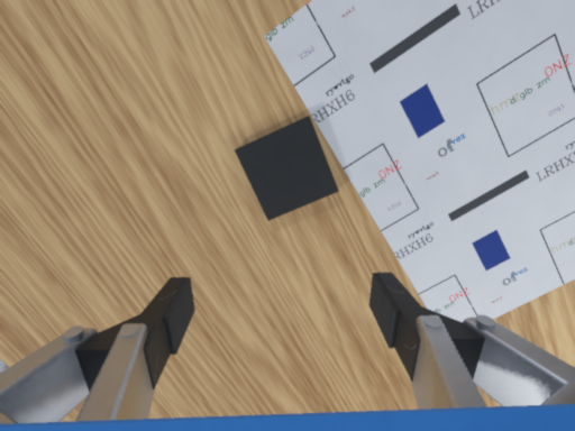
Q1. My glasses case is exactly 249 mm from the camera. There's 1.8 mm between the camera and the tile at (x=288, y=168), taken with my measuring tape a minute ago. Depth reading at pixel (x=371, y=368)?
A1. I'd estimate 270 mm.

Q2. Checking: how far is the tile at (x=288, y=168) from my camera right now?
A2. That 1.8 mm doesn't fit this picture. I'd estimate 211 mm.

